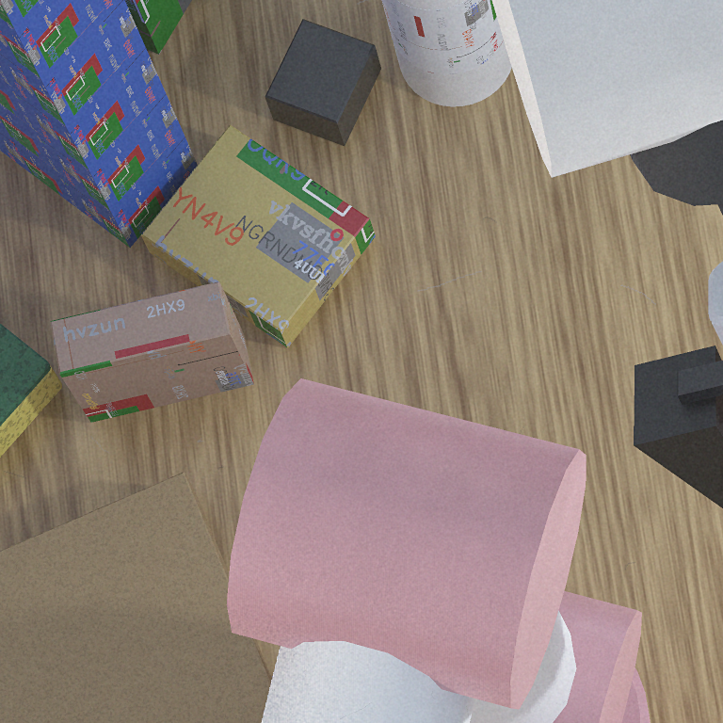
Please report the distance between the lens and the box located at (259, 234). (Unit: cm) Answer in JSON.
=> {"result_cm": 160}
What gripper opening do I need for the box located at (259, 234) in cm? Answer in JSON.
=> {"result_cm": 9}
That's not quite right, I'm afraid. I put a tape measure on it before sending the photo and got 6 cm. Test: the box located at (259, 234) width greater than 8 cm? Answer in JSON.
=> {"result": false}
